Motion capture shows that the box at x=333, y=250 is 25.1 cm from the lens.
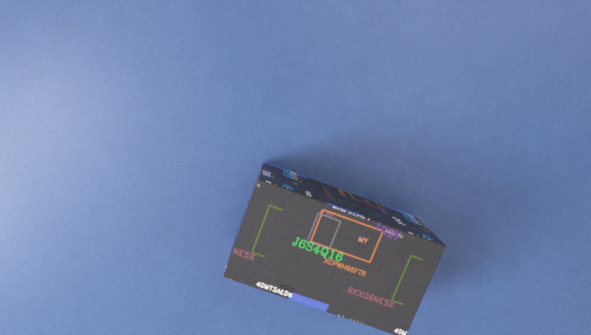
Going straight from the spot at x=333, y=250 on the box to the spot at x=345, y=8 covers 15.1 cm.
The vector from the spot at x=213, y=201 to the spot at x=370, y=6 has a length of 16.2 cm.
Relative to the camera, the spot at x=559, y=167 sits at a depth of 30.9 cm.
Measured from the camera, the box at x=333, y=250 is 25.1 cm away.
